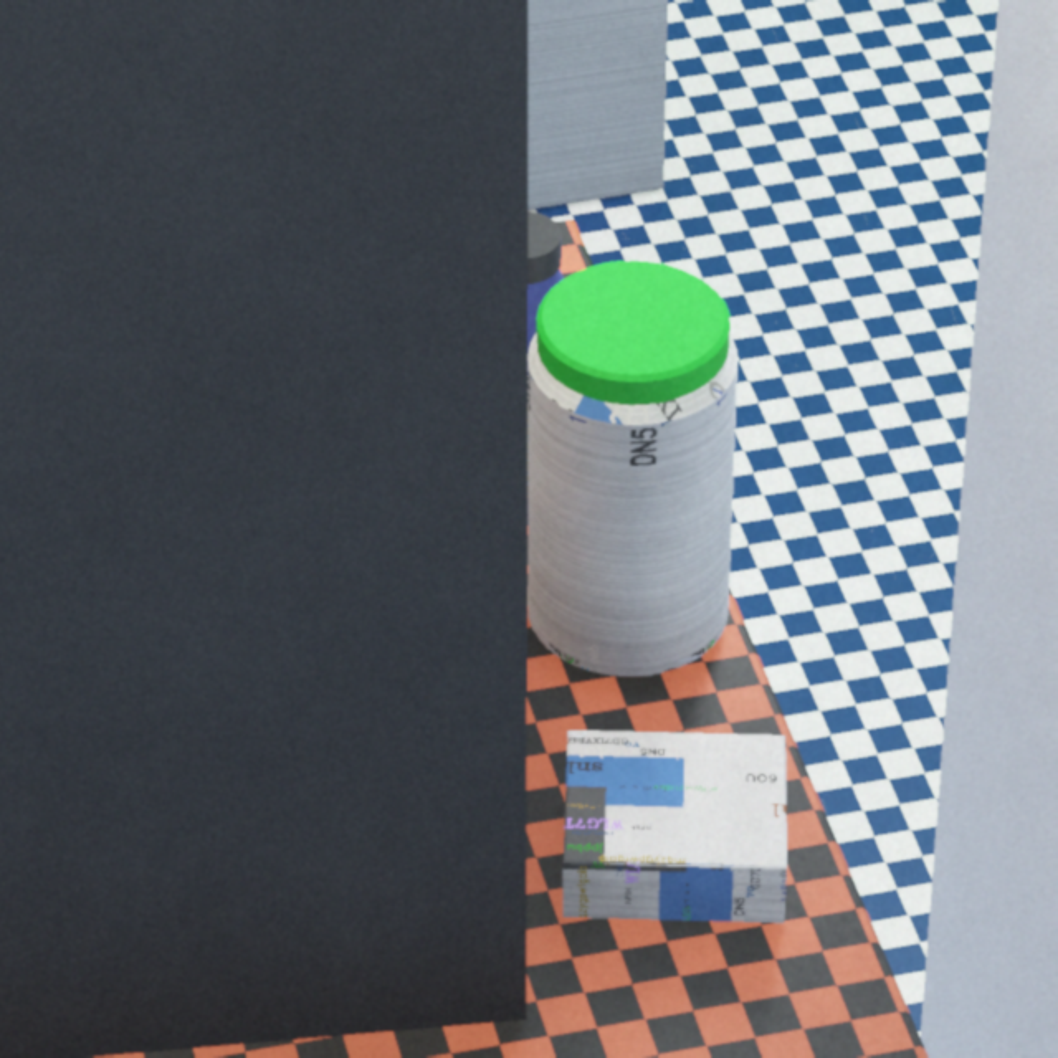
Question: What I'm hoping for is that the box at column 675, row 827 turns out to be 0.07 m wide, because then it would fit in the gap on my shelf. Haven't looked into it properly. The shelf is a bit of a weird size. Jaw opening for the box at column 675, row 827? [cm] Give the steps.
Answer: Depth ≈ 187.3 cm
Endpoints: (566, 824), (786, 829)
Apparent size = √((786 − 566)² + (829 − 824)²) = 220 px
Focal length ≈ 5070 px
Real size = depth × apparent size / focal length = 187.3 × 220 / 5070 = 8.1 cm
